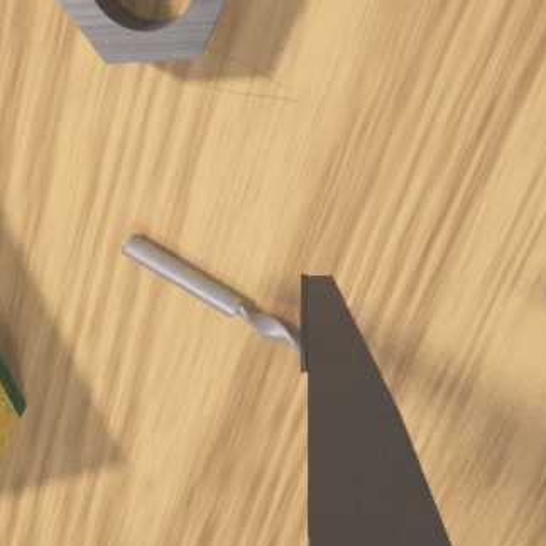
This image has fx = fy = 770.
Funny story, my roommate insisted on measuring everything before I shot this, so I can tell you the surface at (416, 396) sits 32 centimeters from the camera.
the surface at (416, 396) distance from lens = 32 centimeters
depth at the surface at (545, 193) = 28 centimeters
